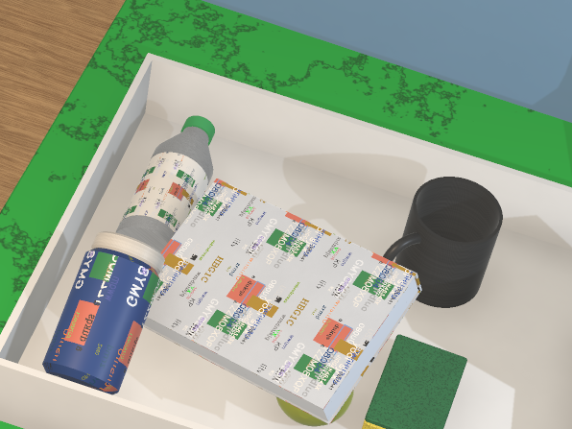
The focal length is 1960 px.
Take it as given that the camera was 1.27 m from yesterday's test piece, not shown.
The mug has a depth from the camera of 1.75 m.
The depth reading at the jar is 1.61 m.
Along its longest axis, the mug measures 0.12 m.
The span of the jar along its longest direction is 0.13 m.
